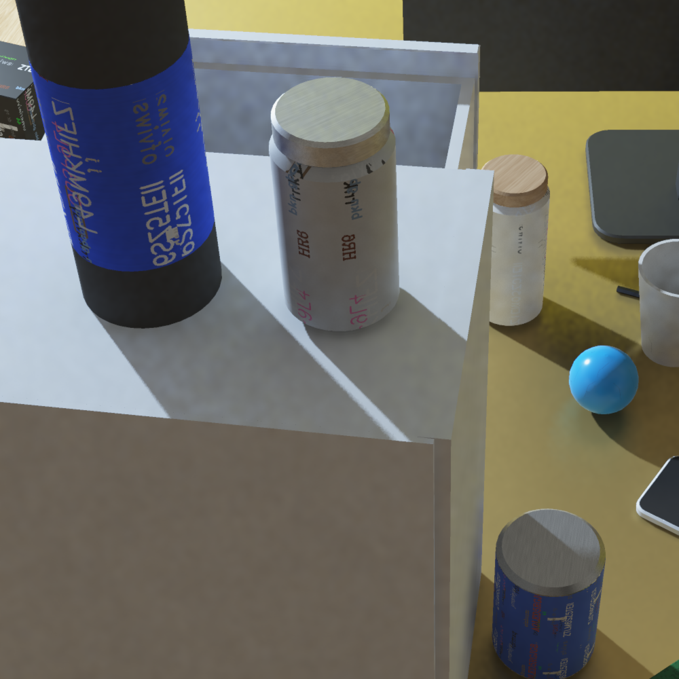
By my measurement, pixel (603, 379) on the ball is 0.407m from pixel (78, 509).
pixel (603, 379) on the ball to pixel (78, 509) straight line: 0.407m
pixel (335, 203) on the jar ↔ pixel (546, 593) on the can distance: 0.293m
